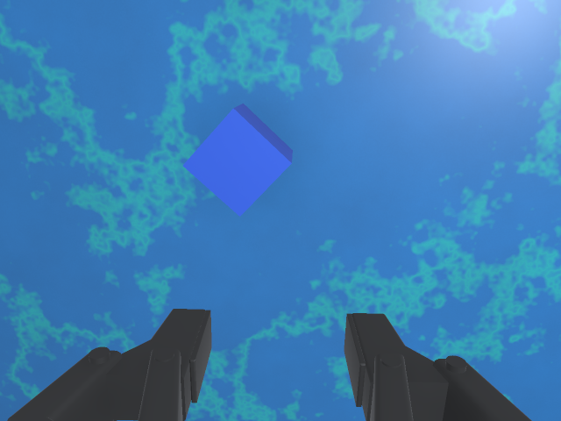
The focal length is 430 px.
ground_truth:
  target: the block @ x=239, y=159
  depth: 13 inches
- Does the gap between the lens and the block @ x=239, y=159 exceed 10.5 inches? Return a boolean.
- true
